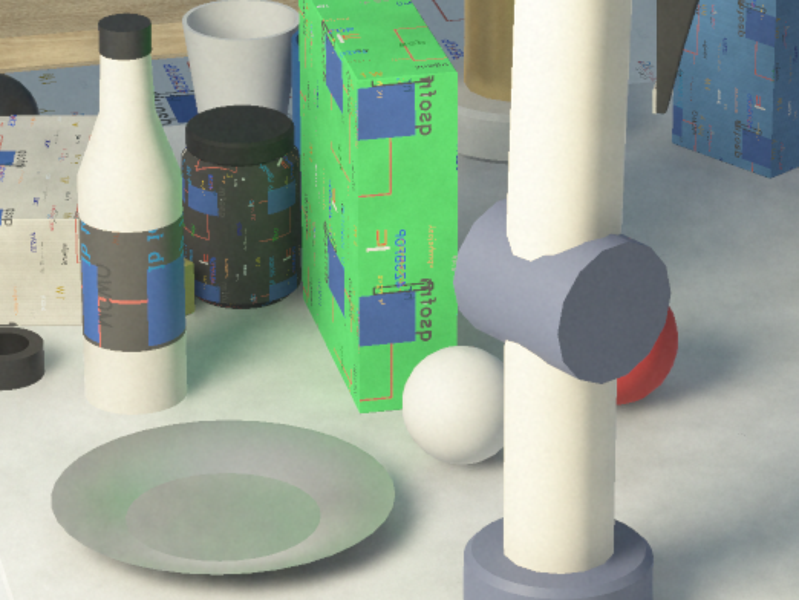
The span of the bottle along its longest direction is 24 centimetres.
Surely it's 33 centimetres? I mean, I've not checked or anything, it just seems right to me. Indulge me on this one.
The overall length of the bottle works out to 24 centimetres.
